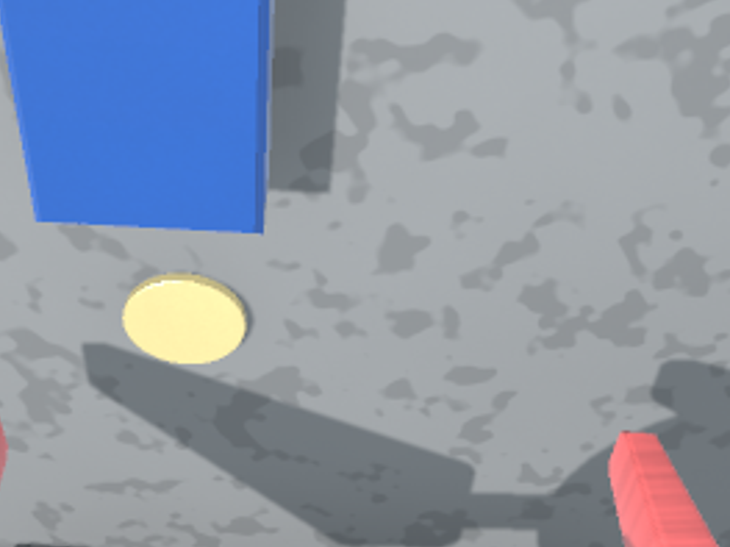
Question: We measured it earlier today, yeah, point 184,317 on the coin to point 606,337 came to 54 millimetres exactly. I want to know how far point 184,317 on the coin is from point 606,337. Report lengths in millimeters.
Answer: 54 millimetres.

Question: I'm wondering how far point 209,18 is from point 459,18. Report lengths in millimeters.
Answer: Roughly 26 millimetres.

